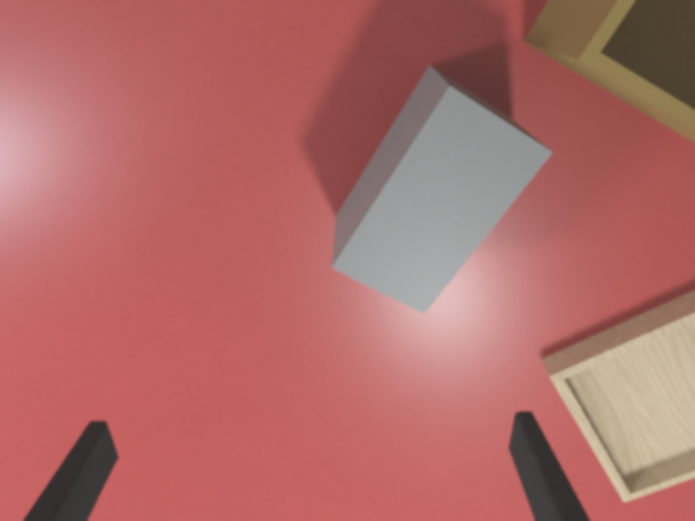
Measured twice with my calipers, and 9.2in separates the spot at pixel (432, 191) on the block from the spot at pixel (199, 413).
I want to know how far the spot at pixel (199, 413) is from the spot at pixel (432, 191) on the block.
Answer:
9.2in
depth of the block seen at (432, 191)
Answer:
8.1in
